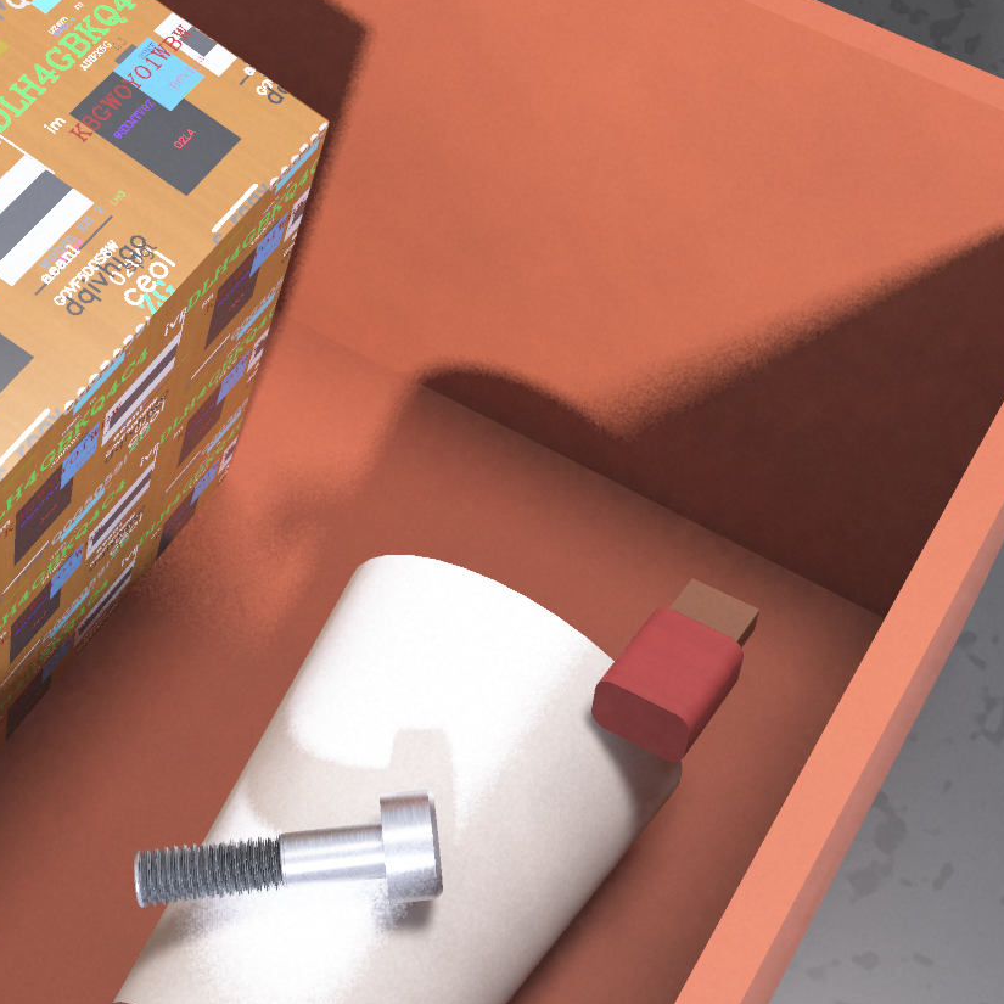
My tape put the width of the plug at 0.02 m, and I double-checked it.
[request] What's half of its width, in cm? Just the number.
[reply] 1
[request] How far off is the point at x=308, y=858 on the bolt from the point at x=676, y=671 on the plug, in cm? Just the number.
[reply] 7.4
